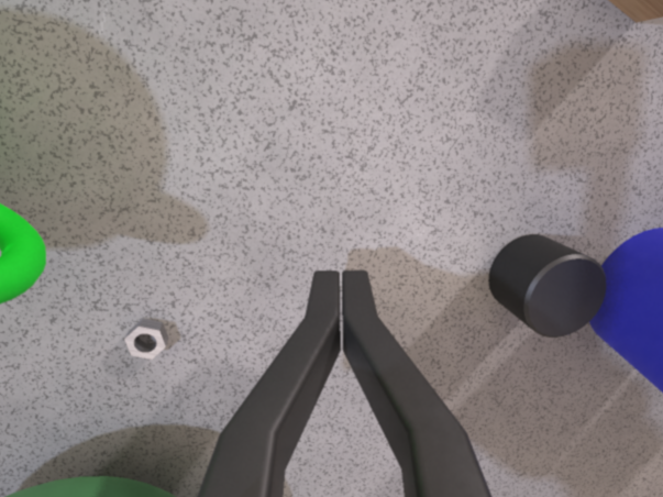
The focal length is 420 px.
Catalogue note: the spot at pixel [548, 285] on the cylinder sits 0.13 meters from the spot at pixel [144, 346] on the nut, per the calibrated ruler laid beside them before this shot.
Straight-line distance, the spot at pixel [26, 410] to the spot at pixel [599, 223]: 0.21 meters.
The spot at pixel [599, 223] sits 0.16 meters from the camera.
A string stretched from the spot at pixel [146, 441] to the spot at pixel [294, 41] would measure 0.14 meters.
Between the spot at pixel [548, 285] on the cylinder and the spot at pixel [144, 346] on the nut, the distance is 0.13 meters.
